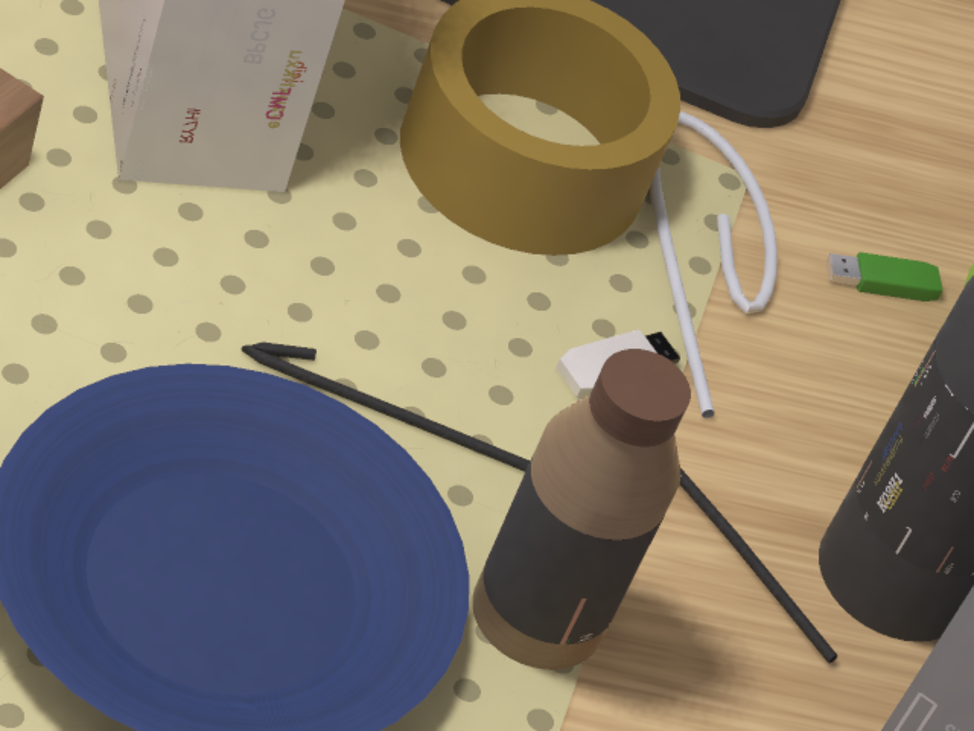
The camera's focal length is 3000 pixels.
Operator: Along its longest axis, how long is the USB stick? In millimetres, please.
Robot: That's around 47 mm.
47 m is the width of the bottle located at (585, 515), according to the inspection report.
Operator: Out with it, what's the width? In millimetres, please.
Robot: That 47 m doesn't fit this picture. I'd estimate 47 mm.
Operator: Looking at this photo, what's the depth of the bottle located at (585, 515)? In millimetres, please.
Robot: 967 mm.
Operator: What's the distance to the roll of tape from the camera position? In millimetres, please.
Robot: Estimated at 1127 mm.
